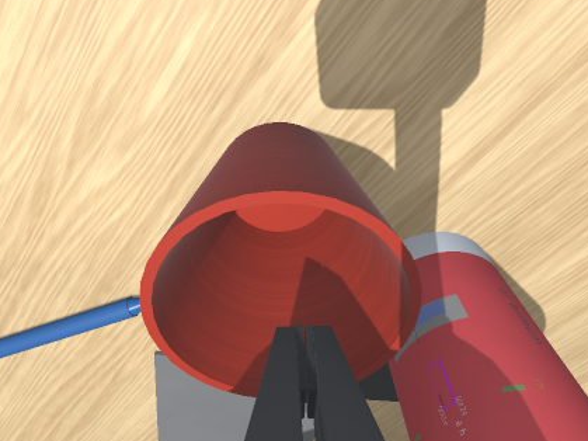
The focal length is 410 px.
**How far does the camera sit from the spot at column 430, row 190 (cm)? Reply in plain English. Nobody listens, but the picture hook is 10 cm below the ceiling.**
Close to 17.5 cm.

